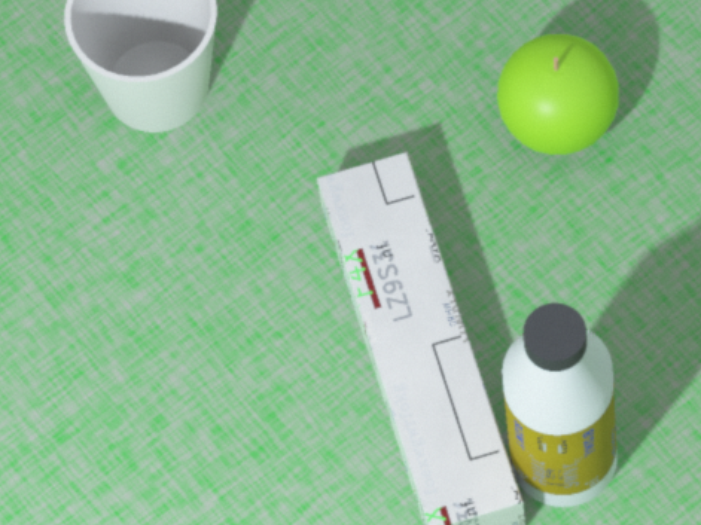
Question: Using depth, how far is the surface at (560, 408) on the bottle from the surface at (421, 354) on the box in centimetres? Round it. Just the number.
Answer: 12

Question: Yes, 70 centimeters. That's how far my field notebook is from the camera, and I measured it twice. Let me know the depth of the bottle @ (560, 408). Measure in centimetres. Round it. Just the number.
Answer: 236

